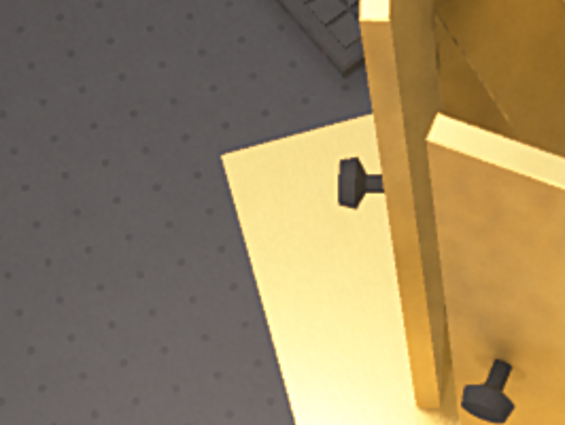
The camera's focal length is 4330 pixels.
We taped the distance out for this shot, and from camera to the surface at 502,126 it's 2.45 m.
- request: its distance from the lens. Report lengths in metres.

2.45

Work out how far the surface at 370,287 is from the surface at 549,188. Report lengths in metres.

0.58

